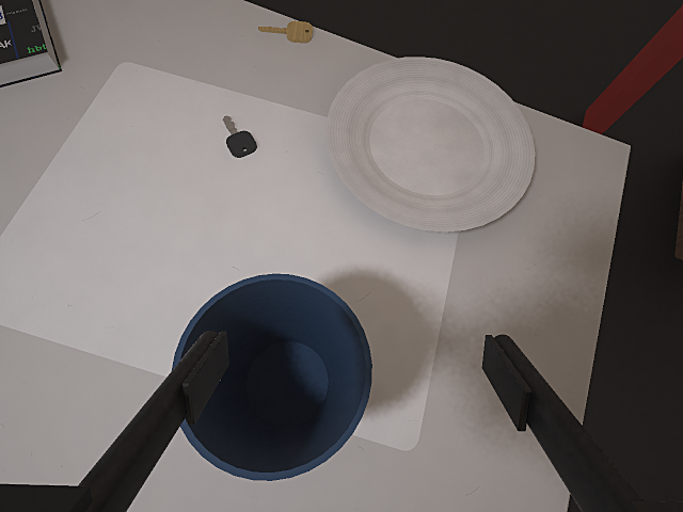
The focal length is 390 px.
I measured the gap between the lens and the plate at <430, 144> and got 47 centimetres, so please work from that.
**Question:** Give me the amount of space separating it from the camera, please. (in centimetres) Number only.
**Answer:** 47

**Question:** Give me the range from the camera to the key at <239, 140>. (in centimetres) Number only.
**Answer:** 45.5

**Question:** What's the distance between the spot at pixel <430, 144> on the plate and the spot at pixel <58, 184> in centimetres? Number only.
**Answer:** 42

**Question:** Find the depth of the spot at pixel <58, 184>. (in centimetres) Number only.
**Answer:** 42.3

